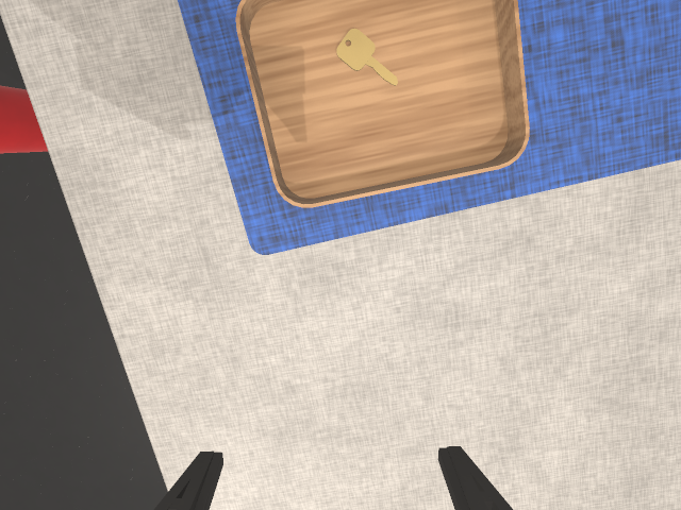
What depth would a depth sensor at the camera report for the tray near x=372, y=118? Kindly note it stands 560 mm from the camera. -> 560 mm
